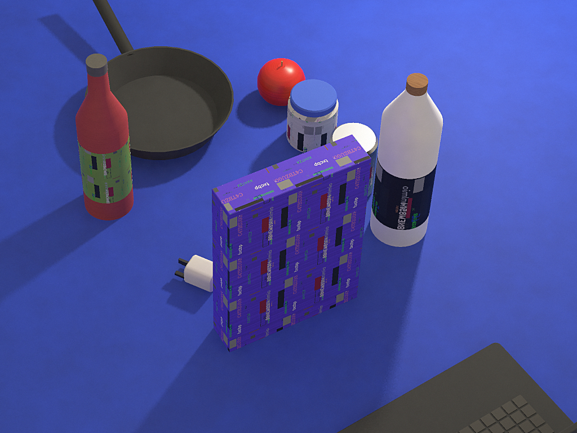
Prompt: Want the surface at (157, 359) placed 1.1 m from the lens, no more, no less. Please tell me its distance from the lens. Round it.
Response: Roughly 2.2 m.

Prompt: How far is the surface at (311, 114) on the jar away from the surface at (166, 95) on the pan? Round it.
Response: Roughly 0.3 m.

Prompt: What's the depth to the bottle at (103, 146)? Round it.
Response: Roughly 2.2 m.

